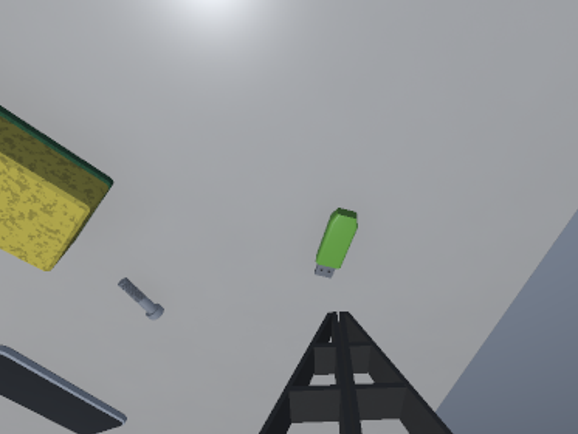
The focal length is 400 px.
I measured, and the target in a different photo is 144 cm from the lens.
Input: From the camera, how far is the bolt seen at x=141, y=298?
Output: 29.4 cm
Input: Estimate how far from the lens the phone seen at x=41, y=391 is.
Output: 38.4 cm
